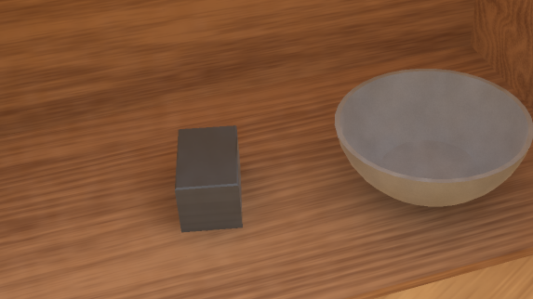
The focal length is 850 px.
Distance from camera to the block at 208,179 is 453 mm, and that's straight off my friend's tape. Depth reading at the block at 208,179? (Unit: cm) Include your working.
Distance from the camera ≈ 45.3 cm, as given
There's nothing to calculate: the depth is 45.3 cm.
